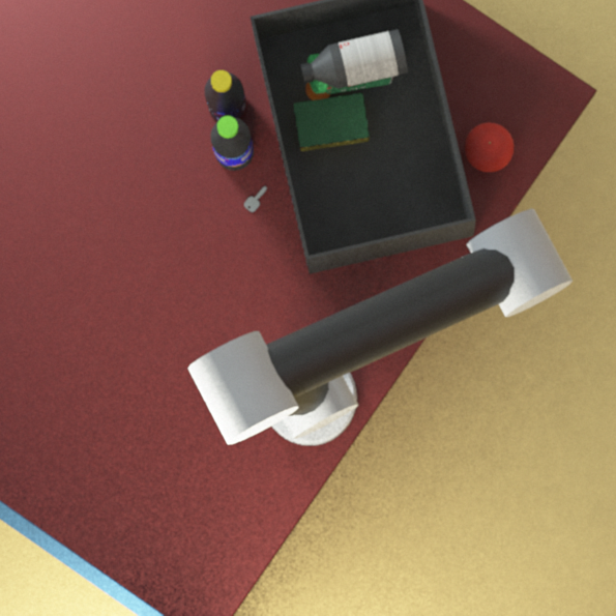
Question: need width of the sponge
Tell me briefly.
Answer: In reality, the sponge is 0.07 m wide.

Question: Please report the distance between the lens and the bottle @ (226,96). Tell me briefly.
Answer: Measured from the camera, the bottle @ (226,96) is 5.55 m away.

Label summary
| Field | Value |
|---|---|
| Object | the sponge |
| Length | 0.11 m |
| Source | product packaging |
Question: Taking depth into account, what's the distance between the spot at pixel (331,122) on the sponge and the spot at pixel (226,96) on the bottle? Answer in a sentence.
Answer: Measured in 3D, the distance from the spot at pixel (331,122) on the sponge to the spot at pixel (226,96) on the bottle is 0.22 m.

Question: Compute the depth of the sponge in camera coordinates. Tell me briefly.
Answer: The scene depth at the sponge is 5.95 m.

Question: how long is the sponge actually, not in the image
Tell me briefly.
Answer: The longest visible dimension of the sponge is 0.11 m.

